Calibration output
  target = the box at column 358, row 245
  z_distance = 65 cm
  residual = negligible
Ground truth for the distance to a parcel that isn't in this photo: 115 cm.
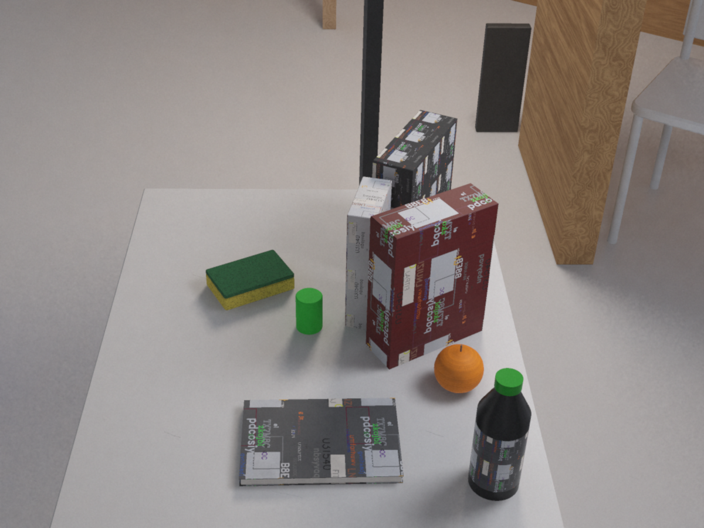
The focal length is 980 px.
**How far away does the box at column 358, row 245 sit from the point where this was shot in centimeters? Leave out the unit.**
65

